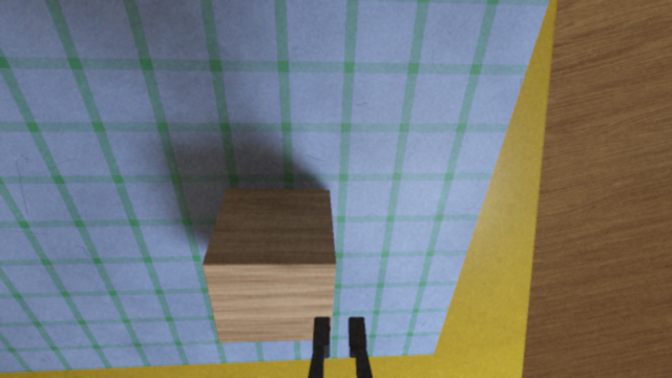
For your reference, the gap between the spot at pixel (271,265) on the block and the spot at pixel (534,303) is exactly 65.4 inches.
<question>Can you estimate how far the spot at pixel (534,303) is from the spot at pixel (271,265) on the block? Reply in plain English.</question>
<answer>It comes to 65.4 inches.</answer>
